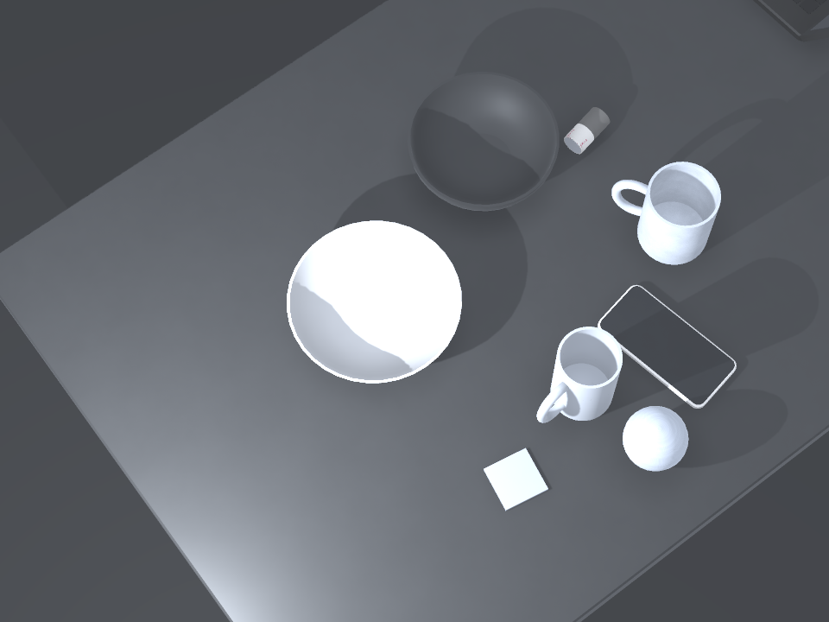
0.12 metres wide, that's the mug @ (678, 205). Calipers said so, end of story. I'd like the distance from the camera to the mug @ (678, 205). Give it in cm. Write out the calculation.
Real size = 12.0 cm, as given
Opposite edges: (637, 227), (720, 198)
Size in pixels = sqrt((720 - 637)^2 + (227 - 198)^2) = 88 px
Focal length: about 1700 px
Depth = focal length * real size / size in pixels = 1700 * 12.0 / 88 = 231.8 cm
